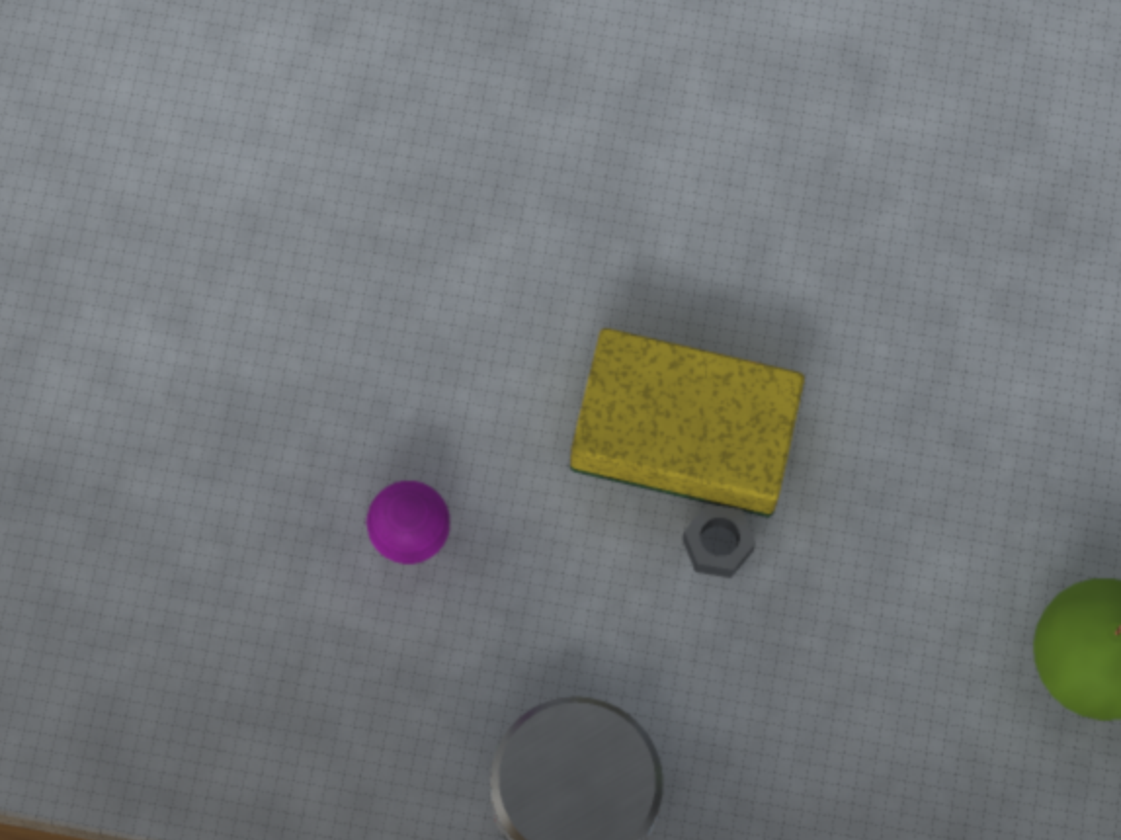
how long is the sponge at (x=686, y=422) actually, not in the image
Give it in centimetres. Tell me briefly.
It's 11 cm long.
Using the given value, 11 cm.
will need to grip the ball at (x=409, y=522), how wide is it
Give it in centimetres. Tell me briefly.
4 cm wide.
